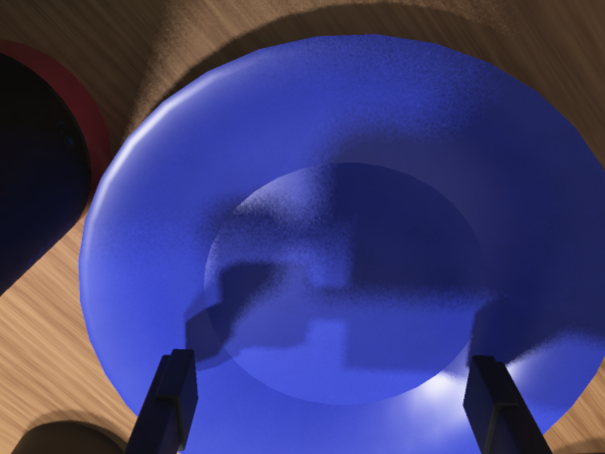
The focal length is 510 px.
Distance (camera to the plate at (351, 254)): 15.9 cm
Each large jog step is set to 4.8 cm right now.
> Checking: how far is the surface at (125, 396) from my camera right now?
16.9 cm
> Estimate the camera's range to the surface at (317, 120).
13.5 cm
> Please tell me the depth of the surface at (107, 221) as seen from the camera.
14.4 cm
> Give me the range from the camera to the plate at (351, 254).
15.9 cm
